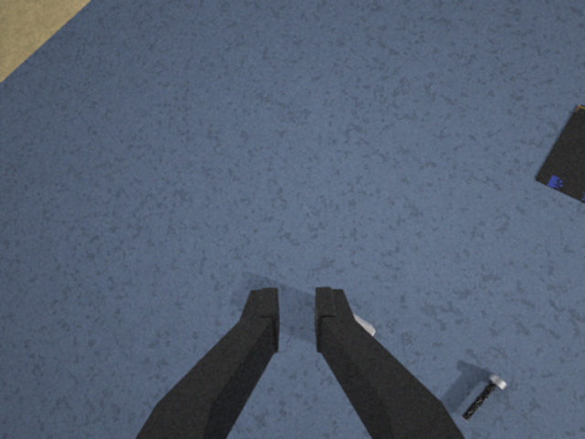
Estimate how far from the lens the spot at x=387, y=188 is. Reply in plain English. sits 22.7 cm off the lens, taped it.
That's 22.7 cm.

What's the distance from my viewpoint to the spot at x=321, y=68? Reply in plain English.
26.3 cm.

